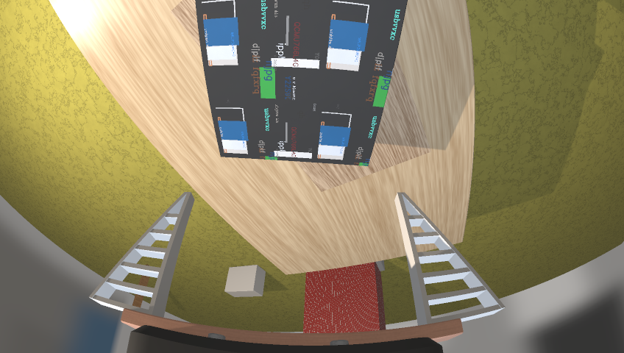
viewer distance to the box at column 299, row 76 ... 25.5 cm.
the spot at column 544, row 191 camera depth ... 137.1 cm.
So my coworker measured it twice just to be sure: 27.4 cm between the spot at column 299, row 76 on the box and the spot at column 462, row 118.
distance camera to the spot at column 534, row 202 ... 146 cm.
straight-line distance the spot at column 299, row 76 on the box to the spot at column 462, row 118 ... 27.4 cm.
